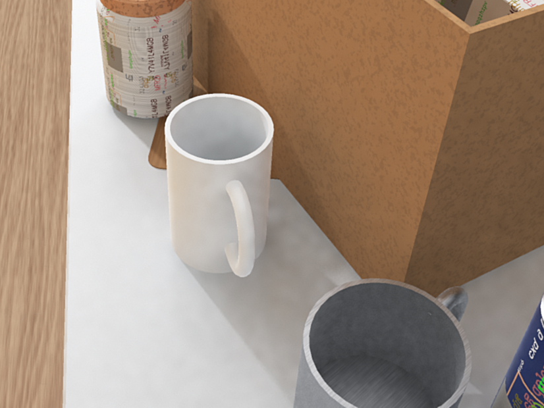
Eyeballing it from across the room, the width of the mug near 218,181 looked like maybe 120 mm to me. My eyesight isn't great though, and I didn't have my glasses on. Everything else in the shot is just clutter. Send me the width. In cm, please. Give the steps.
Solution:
Depth: about 48.8 cm
Edges: (168, 180), (269, 188)
Span in pixels = sqrt((269 - 168)^2 + (188 - 180)^2) = 101 px
Focal length: about 760 px
Physical span = depth * span in pixels / focal length = 48.8 * 101 / 760 = 6.5 cm
